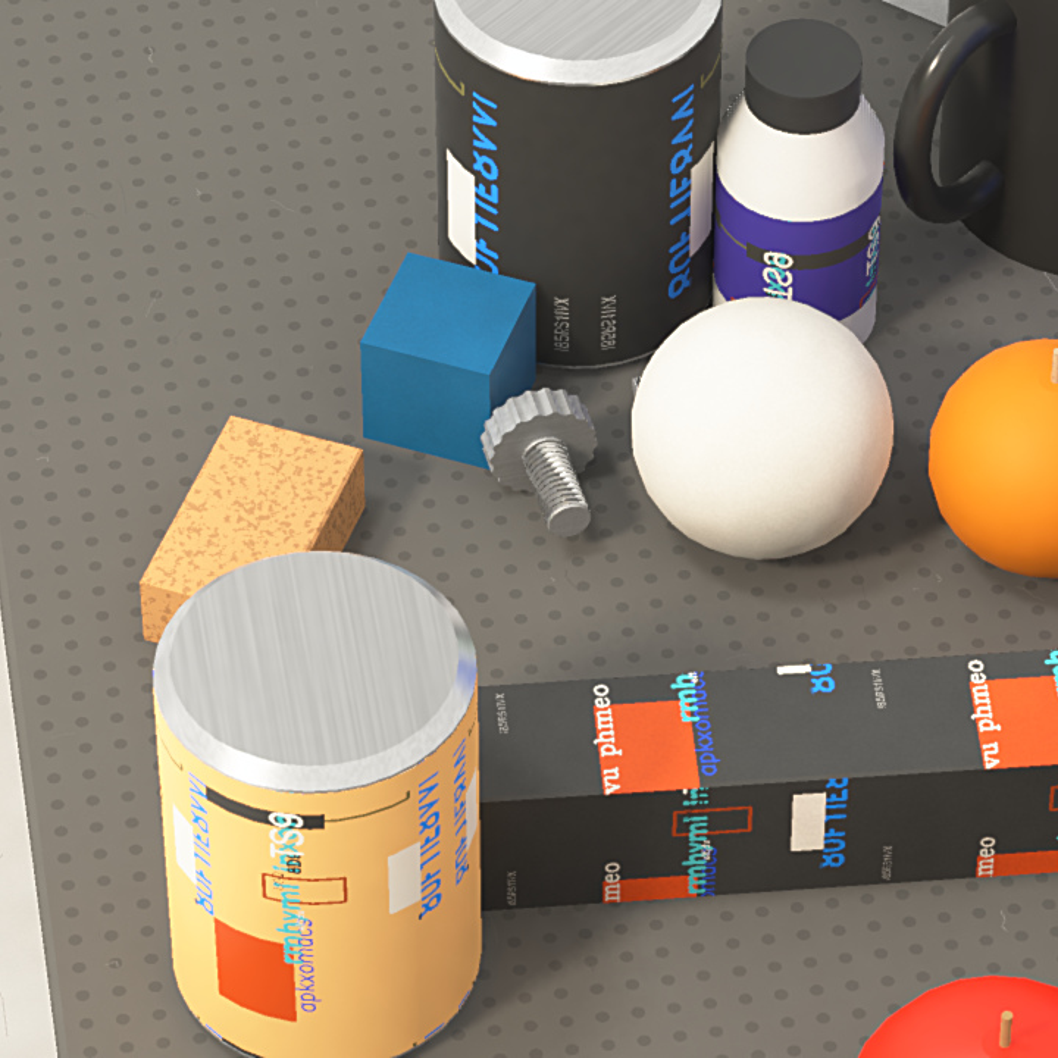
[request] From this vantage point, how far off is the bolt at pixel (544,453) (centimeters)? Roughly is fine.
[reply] About 159 cm
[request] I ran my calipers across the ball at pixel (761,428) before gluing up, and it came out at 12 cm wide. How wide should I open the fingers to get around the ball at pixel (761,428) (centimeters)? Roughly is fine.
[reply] 12 cm
